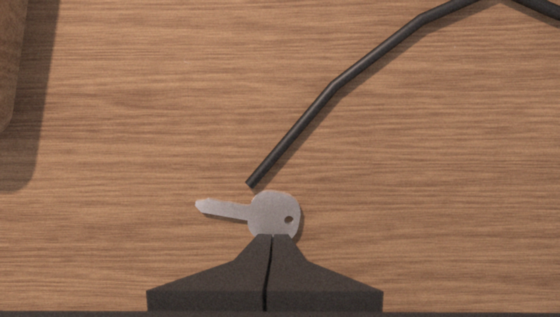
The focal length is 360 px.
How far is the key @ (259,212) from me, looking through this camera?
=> 15.1 centimetres.
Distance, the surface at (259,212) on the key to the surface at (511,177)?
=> 10.8 centimetres.
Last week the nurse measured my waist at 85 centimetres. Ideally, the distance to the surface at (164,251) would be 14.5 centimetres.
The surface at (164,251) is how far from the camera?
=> 15.9 centimetres.
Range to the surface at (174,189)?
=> 15.4 centimetres.
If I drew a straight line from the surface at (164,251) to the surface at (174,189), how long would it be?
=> 2.9 centimetres.
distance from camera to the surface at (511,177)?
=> 15.1 centimetres.
